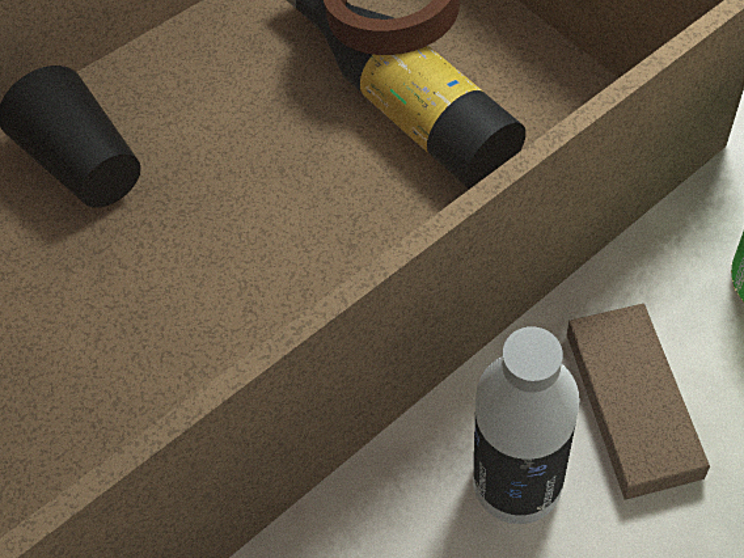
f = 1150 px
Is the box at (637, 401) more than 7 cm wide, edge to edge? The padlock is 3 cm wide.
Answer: no
